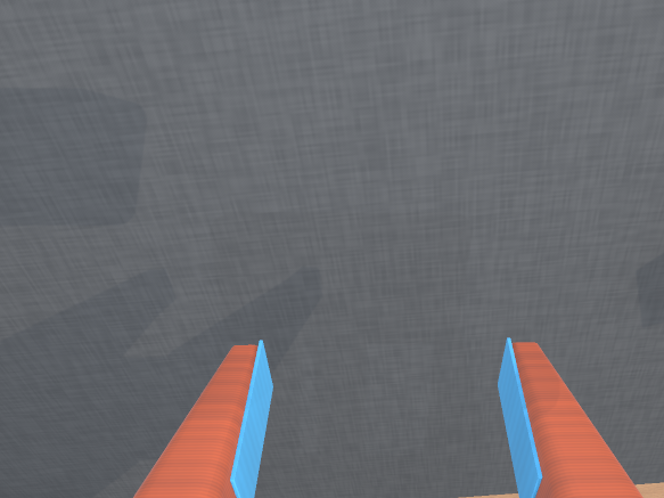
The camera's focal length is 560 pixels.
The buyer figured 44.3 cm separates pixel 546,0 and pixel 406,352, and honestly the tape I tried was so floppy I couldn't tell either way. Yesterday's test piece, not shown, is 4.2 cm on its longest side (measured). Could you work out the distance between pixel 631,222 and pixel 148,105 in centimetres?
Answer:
As the crow flies, pixel 631,222 to pixel 148,105 is 14.9cm.
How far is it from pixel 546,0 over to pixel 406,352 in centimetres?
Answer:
Measured in 3D, the distance from pixel 546,0 to pixel 406,352 is 13.3cm.
